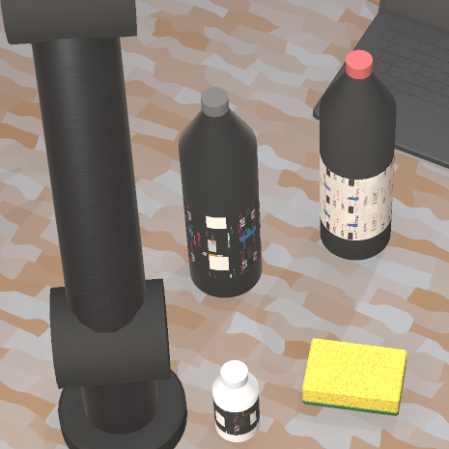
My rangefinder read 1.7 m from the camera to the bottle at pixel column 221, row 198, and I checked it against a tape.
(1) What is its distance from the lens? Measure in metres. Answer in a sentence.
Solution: The z-distance from the camera to the bottle at pixel column 221, row 198 is 1.7 m.
